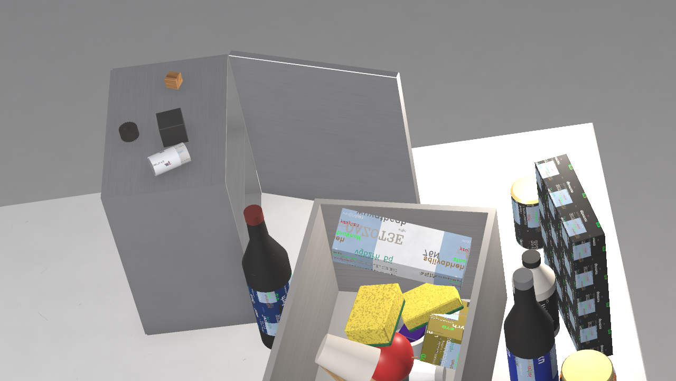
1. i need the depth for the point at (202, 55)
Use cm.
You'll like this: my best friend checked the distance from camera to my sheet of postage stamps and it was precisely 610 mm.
522
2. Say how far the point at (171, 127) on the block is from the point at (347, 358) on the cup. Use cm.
48
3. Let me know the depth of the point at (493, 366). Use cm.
321
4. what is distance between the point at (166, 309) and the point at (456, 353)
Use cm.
52
